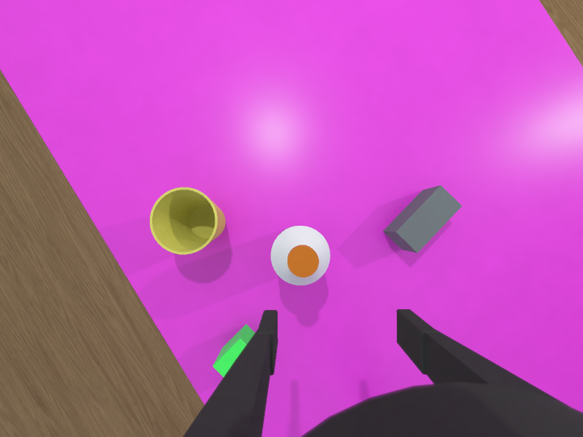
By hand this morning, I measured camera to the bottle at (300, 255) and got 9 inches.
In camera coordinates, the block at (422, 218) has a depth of 13 inches.
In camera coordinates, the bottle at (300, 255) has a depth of 9 inches.
